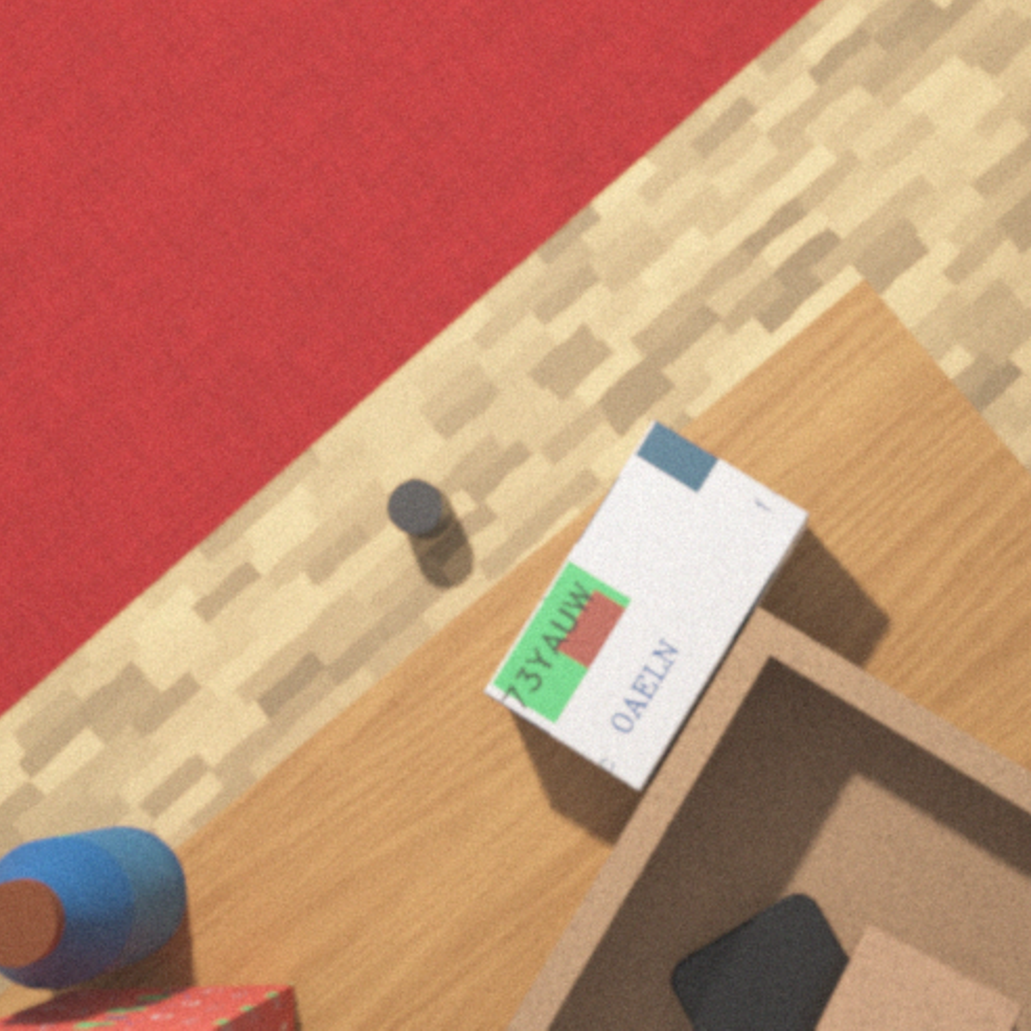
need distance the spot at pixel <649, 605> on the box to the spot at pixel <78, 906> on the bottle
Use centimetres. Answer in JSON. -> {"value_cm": 24}
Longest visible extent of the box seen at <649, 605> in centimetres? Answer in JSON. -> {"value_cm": 12.4}
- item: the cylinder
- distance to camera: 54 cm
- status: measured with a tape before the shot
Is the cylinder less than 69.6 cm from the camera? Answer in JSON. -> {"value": true}
